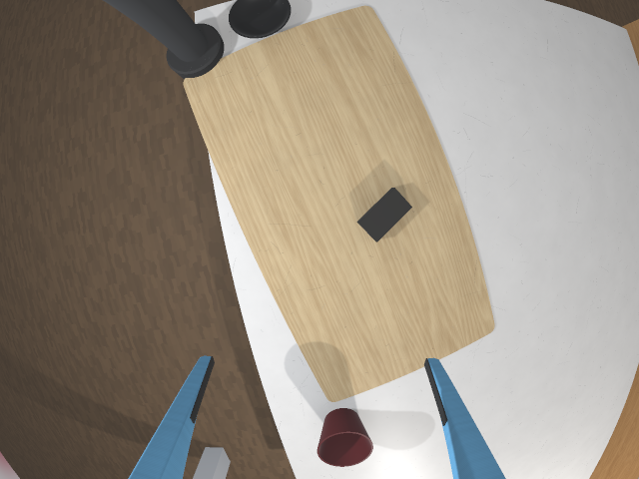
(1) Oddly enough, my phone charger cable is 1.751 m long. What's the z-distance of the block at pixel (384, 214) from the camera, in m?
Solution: roughly 0.408 m
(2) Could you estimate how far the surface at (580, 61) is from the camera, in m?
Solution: roughly 0.387 m
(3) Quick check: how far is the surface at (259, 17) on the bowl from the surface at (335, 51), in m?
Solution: roughly 0.133 m
